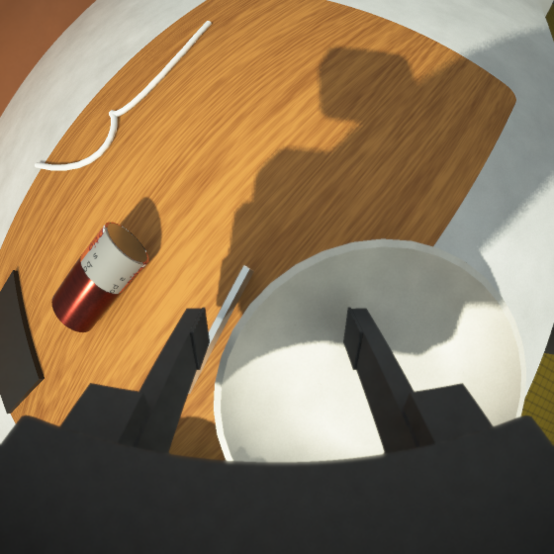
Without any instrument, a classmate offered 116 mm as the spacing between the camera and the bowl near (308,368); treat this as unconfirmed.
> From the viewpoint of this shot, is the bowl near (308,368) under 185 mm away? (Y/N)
Y
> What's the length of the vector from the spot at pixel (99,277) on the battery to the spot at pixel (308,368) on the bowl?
114 mm
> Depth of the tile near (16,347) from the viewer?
168 mm
